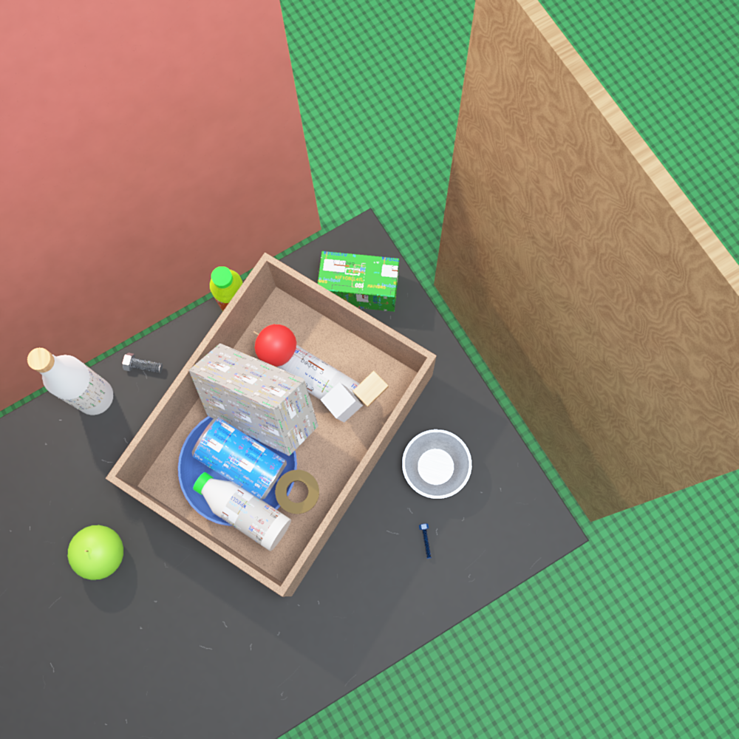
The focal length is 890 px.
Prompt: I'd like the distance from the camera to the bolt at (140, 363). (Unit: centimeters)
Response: 140 cm

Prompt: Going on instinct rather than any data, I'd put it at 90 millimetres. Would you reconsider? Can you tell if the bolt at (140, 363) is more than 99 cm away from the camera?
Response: Yes

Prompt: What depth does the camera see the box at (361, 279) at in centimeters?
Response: 137 cm

